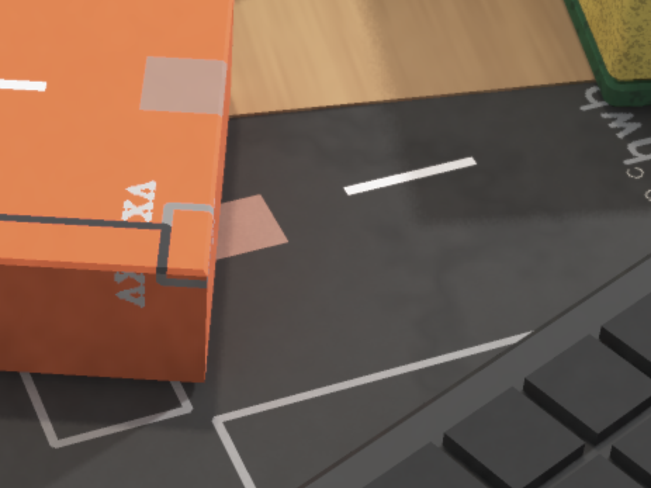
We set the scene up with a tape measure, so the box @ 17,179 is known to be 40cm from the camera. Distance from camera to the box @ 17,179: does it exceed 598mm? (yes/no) no
